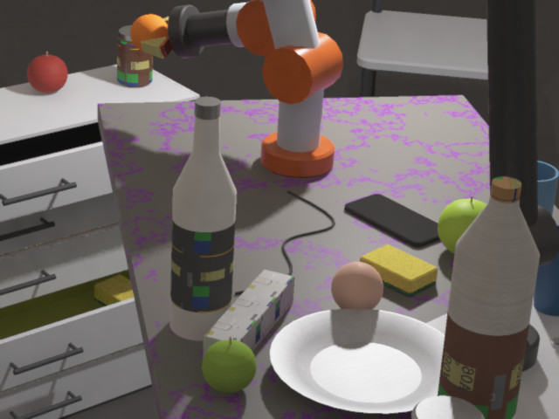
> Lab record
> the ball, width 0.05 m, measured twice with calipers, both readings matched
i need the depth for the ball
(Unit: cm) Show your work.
Physical size ~ 5.0 cm (your figure)
Opposite edges: (332, 285), (383, 285)
Size in the image = 383 - 332 = 51 px
Focal length ~ 1400 px
Distance from the camera = focal length * physical size / size in the image = 1400 * 5.0 / 51 = 137.3 cm
